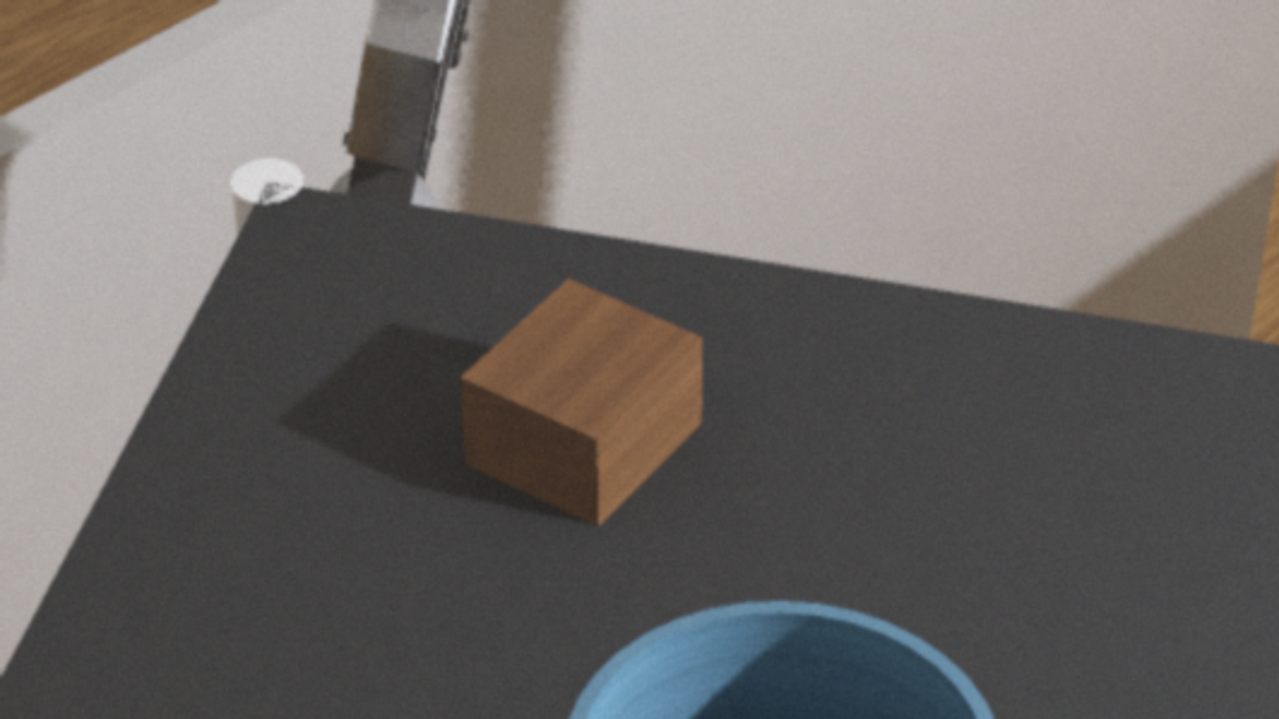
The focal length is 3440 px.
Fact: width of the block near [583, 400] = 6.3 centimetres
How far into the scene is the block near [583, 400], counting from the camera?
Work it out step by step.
Real size ≈ 6.3 cm (your figure)
Edges: (485, 355), (677, 444)
Size in pixels = sqrt((677 - 485)^2 + (444 - 355)^2) = 212 px
Depth = focal length * real size / size in pixels = 3440 * 6.3 / 212 = 102.2 cm
